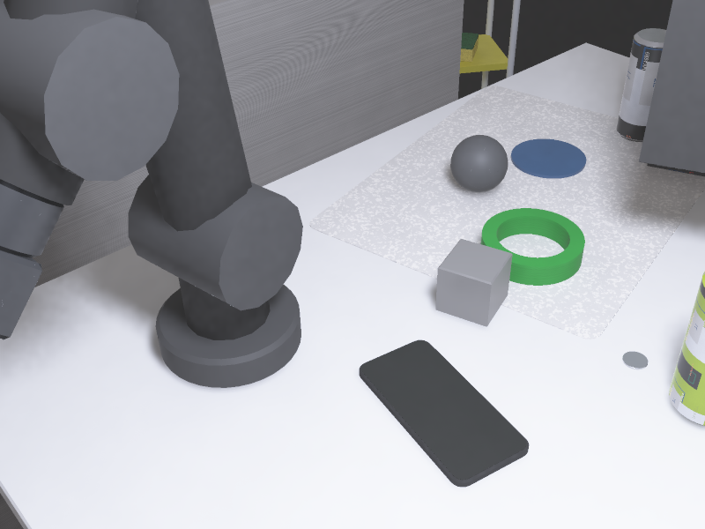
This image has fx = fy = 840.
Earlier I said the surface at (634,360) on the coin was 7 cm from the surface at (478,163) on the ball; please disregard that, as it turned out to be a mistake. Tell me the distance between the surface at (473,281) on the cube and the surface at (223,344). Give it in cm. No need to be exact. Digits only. 24
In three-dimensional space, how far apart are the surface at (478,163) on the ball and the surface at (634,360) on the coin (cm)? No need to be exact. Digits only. 30
